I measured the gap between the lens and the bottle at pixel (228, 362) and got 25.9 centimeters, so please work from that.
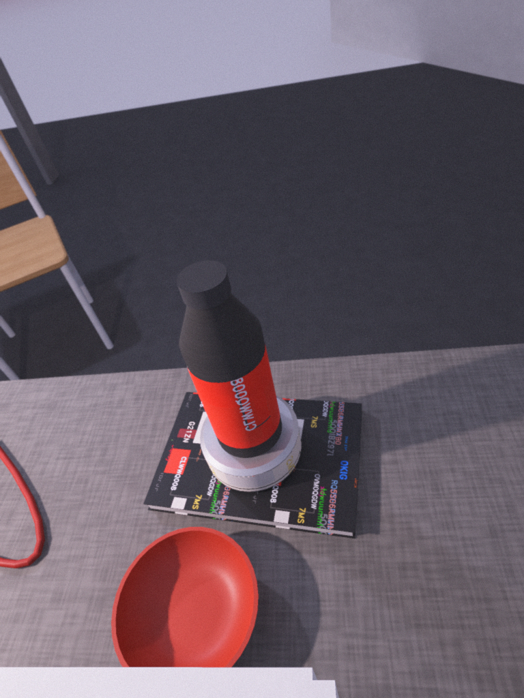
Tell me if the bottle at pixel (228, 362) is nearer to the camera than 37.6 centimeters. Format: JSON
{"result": true}
